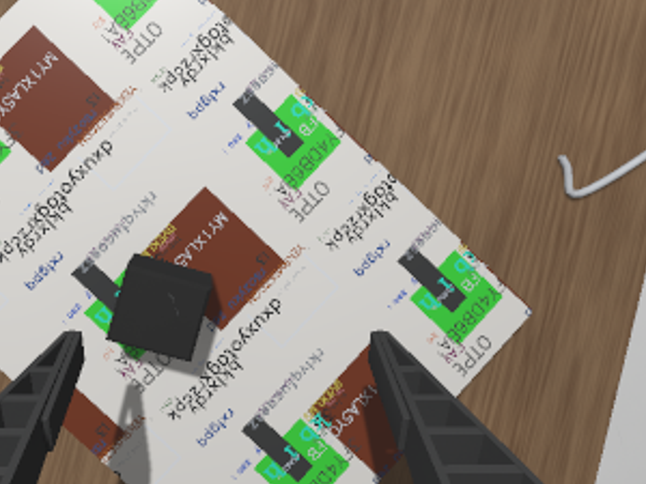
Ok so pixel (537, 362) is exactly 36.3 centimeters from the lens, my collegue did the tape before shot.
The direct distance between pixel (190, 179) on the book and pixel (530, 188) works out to 20.6 centimeters.
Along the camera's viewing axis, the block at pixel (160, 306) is 25.4 centimeters out.
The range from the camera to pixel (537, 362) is 36.3 centimeters.
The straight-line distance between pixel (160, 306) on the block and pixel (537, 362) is 23.5 centimeters.
